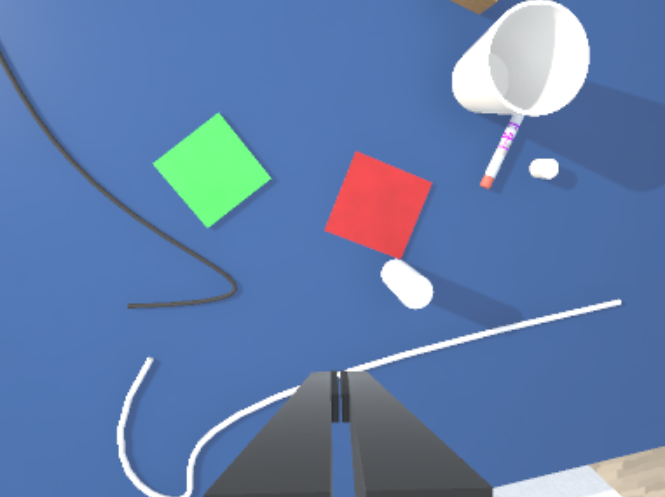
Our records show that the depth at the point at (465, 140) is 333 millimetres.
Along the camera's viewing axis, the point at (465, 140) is 333 millimetres out.
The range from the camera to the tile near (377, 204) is 331 millimetres.
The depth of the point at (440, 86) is 323 millimetres.
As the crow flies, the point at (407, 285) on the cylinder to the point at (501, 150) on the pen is 132 millimetres.
